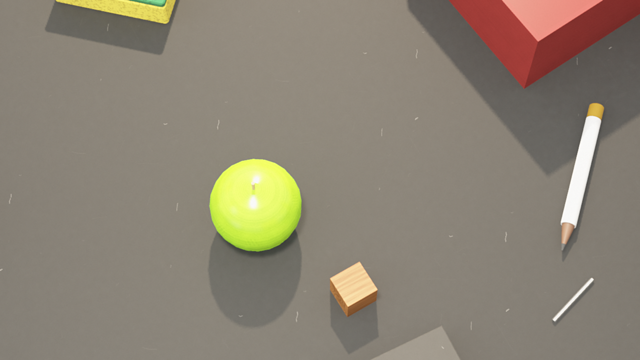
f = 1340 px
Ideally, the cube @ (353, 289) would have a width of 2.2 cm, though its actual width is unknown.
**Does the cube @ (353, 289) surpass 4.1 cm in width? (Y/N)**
N

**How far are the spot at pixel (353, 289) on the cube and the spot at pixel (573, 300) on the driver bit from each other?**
17 cm

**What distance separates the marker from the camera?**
105.8 cm

